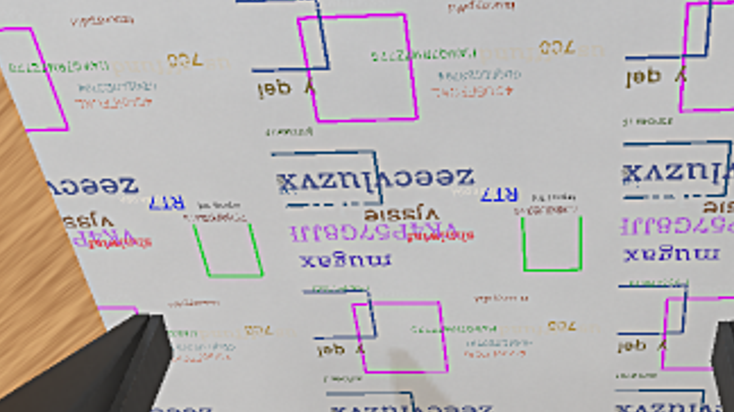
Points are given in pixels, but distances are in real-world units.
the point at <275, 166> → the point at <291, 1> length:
0.037 m.
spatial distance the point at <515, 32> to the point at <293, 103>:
0.046 m.
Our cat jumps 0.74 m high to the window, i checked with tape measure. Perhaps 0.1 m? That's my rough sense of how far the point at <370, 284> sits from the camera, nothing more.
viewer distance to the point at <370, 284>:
0.208 m.
